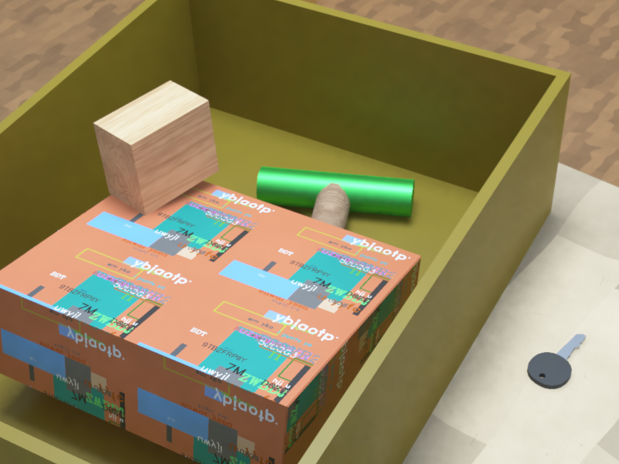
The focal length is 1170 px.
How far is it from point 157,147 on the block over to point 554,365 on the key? Approx. 28 cm
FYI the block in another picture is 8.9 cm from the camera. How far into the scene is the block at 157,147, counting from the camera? Approx. 71 cm
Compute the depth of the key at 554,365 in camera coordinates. Approx. 72.5 cm
